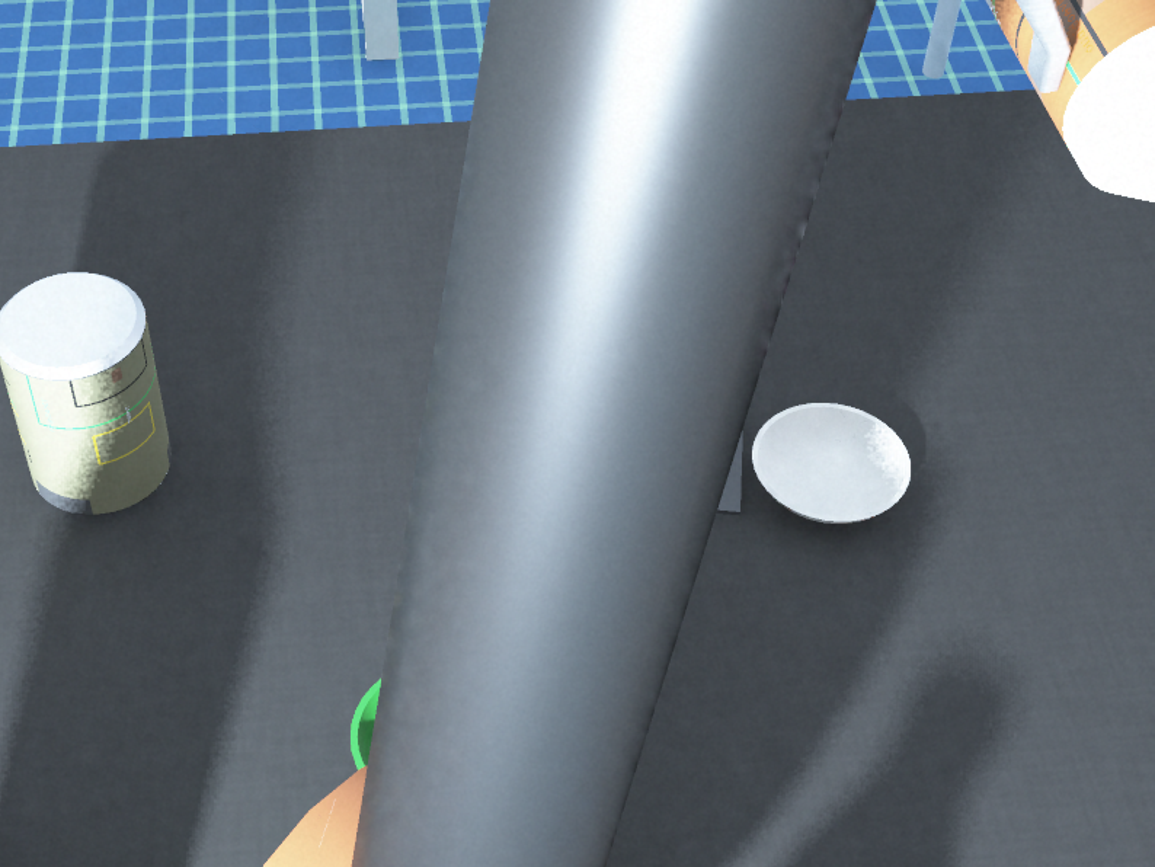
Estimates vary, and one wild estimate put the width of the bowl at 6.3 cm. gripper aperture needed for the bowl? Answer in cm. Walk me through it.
Distance: about 95.2 cm
Edge pixels: (754, 463), (909, 463)
Span in the image = 909 - 754 = 155 px
Focal length: about 1820 px
True span = distance * span in the image / focal length = 95.2 * 155 / 1820 = 8.1 cm
